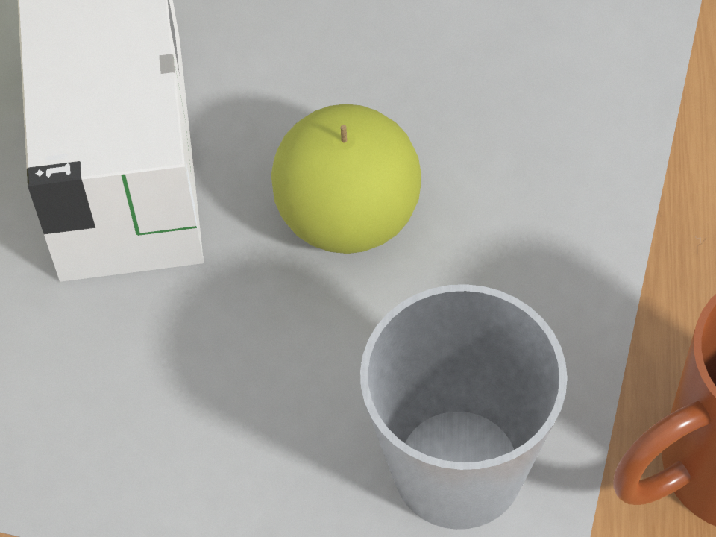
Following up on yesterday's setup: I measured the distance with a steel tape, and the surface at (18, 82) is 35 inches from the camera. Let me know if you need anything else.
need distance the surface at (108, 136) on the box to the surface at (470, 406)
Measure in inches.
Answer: 8 inches
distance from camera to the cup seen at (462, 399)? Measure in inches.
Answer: 31 inches
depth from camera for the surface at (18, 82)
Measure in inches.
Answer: 35 inches
